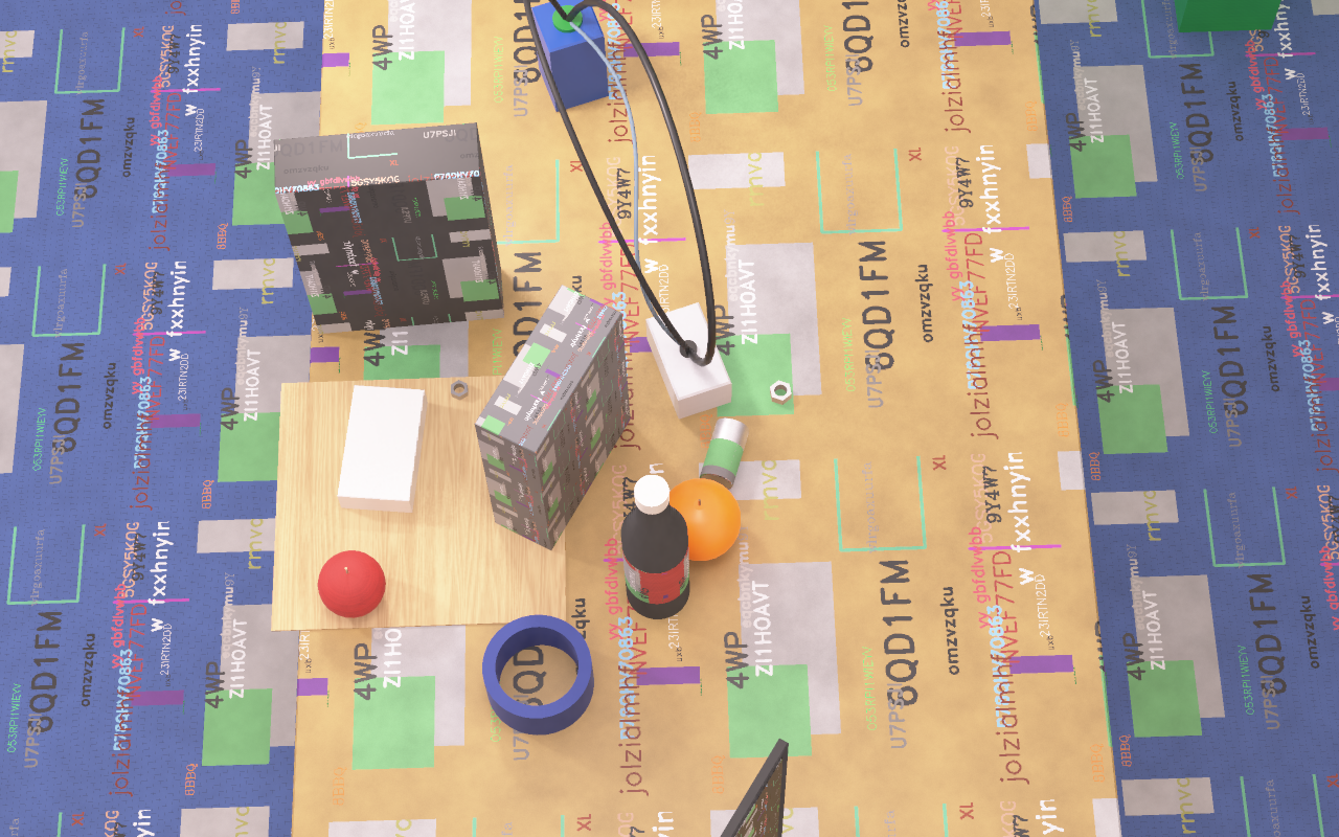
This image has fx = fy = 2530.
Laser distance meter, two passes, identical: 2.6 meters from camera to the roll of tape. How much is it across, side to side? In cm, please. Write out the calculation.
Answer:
Depth ≈ 260.0 cm (from the question)
Opposite edges: (485, 685), (591, 664)
Span in the image = √((591 - 485)² + (685 - 664)²) = 108 px
Physical span = depth × span in the image / focal length = 260.0 × 108 / 2530 = 11.1 cm
